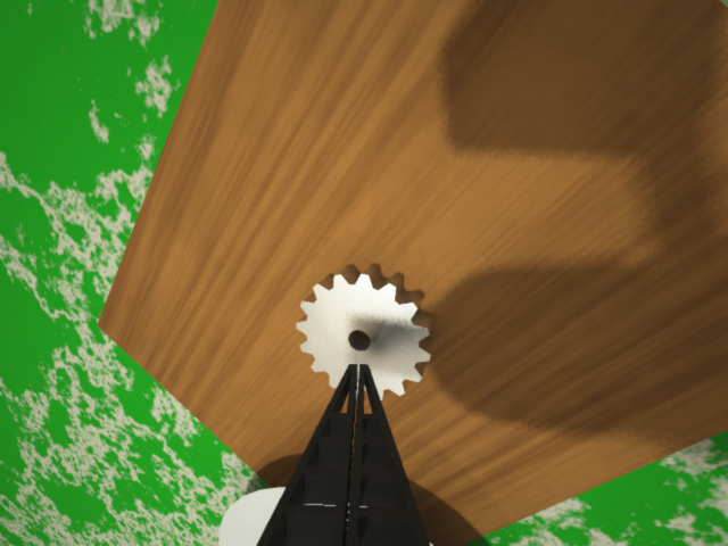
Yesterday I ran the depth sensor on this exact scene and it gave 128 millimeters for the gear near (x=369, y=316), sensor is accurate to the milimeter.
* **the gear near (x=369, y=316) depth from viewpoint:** 128 millimeters.
